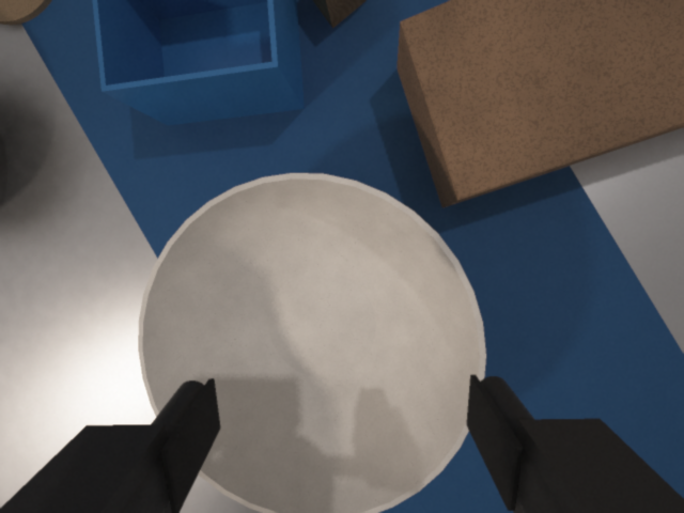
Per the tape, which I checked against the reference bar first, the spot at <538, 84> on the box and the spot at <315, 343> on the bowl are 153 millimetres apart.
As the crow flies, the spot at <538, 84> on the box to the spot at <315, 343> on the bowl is 153 millimetres.
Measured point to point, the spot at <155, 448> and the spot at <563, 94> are 166 millimetres apart.
